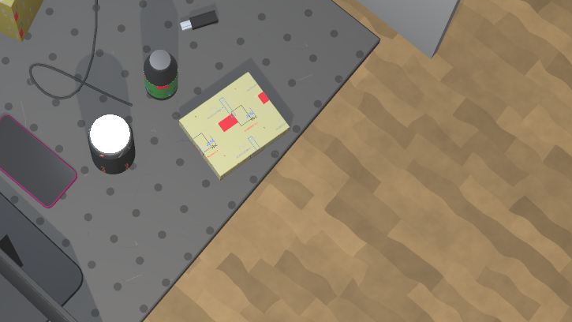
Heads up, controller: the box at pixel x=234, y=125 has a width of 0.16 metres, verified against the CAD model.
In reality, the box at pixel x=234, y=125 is 0.16 metres wide.
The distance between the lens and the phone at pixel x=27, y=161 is 3.72 metres.
